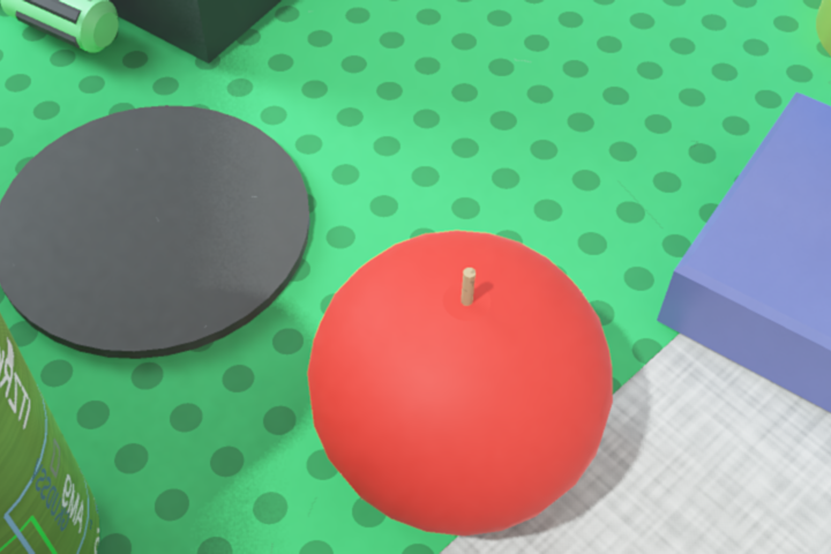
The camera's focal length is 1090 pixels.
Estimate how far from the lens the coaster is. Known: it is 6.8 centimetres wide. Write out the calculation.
True size ≈ 6.8 cm (given)
Edge pixels: (0, 282), (302, 181)
Apparent size = √((302 − 0)² + (282 − 181)²) = 318 px
Depth = focal length × true size / apparent size = 1090 × 6.8 / 318 = 23.3 cm
